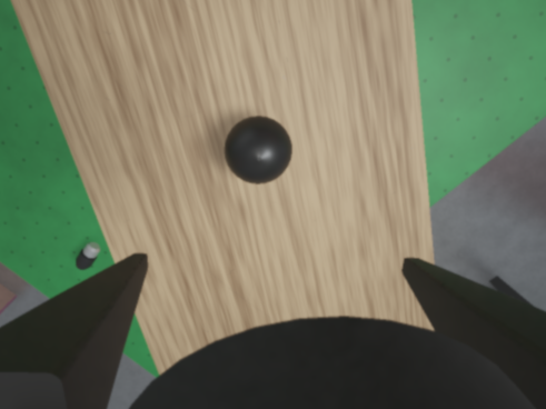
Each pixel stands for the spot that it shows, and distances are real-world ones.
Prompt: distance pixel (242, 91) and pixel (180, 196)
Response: 13.4 centimetres

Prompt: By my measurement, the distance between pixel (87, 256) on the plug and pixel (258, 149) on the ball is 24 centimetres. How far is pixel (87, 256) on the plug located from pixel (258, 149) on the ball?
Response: 24 centimetres

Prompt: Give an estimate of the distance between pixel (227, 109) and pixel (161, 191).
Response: 11.7 centimetres

